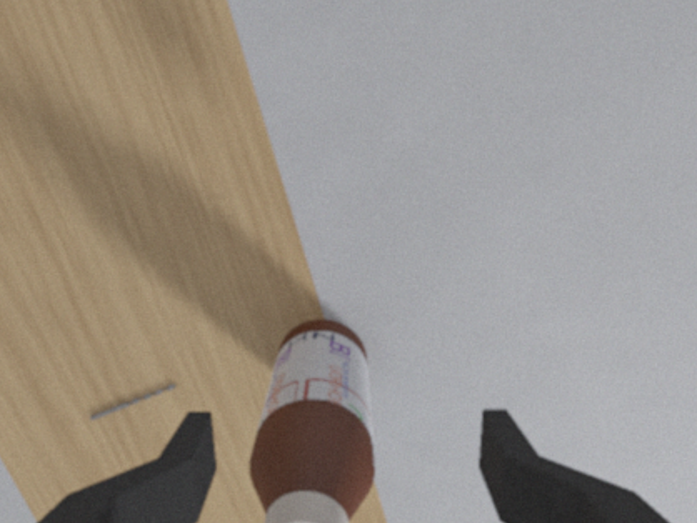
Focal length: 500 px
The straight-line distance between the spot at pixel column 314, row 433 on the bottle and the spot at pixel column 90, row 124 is 7.4 inches.
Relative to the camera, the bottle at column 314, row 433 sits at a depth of 7.5 inches.
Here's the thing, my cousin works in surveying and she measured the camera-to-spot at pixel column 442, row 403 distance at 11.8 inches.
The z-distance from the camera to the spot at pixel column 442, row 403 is 11.8 inches.
